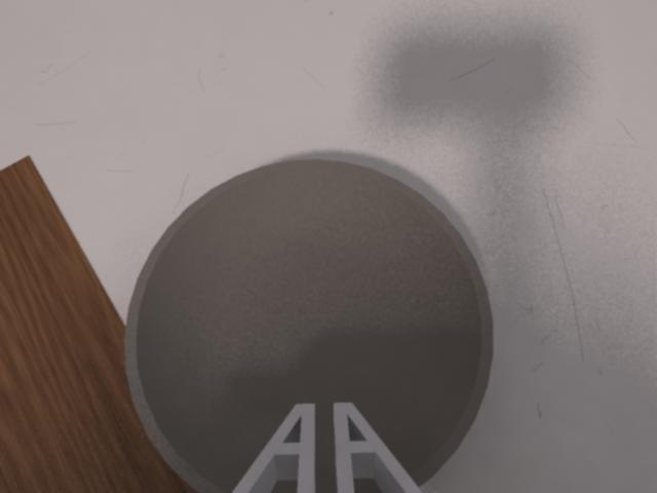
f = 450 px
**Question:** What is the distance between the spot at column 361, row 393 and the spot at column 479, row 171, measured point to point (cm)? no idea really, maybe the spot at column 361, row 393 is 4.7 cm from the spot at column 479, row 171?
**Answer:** About 8.5 cm

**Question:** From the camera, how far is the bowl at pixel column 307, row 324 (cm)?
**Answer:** About 13.2 cm

